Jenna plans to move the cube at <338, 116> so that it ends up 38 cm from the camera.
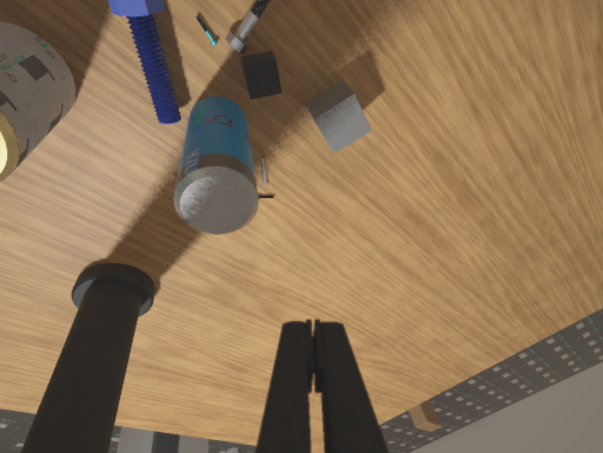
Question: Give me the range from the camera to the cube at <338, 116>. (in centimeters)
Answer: 28.9

